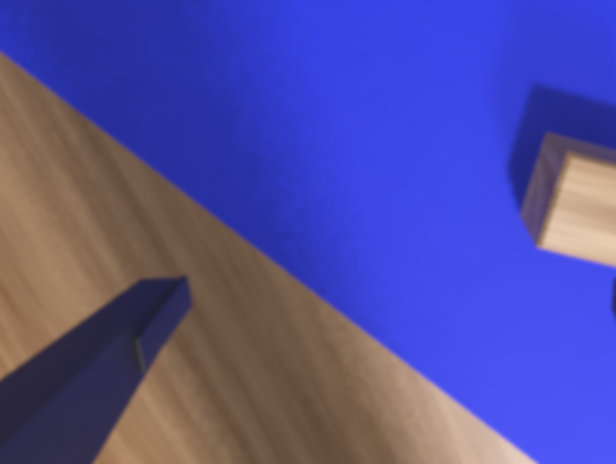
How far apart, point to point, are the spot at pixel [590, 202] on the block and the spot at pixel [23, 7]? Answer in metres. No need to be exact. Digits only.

0.18

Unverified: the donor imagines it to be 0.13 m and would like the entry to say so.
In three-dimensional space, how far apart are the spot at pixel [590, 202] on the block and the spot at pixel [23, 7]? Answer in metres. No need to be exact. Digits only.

0.18

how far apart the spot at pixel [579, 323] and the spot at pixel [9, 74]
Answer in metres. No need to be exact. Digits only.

0.2

